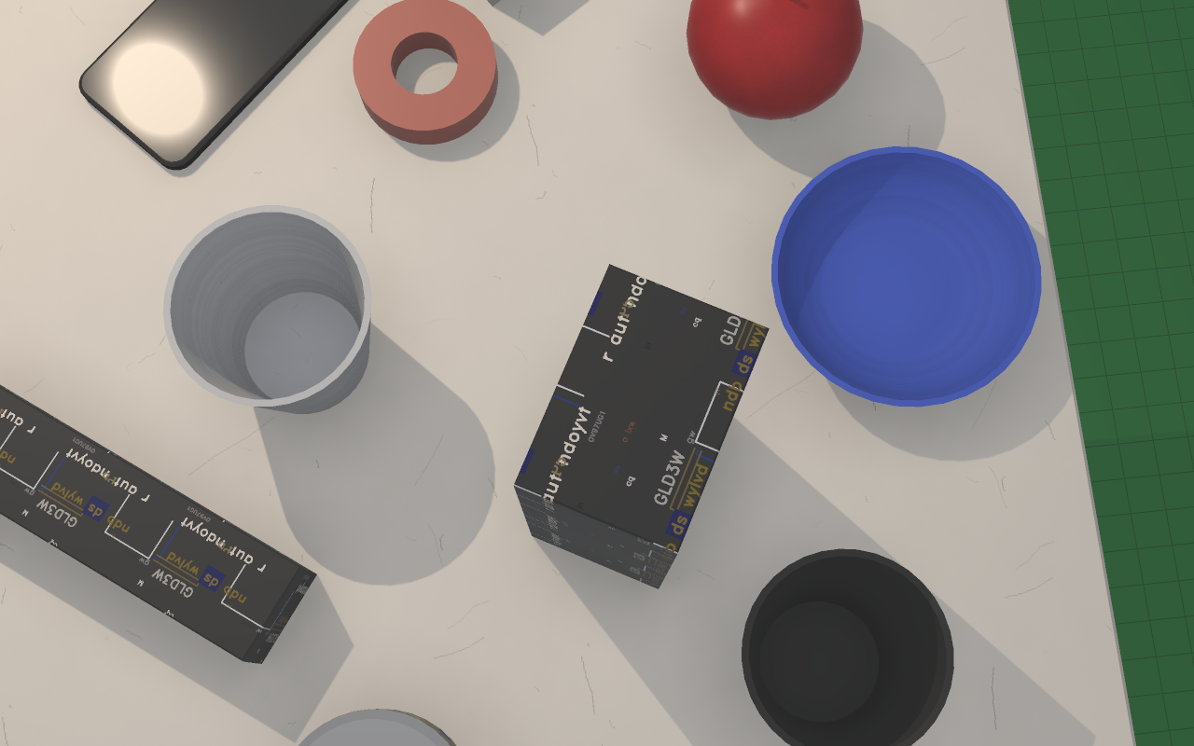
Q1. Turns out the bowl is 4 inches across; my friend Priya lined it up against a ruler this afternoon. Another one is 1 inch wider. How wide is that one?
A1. That would be 5 inches.

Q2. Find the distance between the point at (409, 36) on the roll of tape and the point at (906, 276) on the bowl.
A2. 9 inches

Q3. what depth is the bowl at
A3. The camera is 24 inches from the bowl.

